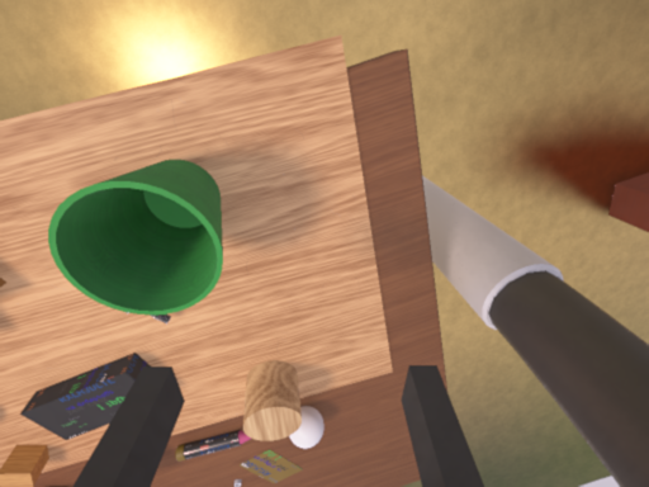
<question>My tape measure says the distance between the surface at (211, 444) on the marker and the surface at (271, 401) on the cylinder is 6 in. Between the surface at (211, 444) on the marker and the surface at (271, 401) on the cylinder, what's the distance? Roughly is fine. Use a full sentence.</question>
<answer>The 3D distance between the surface at (211, 444) on the marker and the surface at (271, 401) on the cylinder comes to 6 in.</answer>
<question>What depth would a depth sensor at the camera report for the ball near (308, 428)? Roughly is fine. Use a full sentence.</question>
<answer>The camera is separated from the ball near (308, 428) by 14 in.</answer>
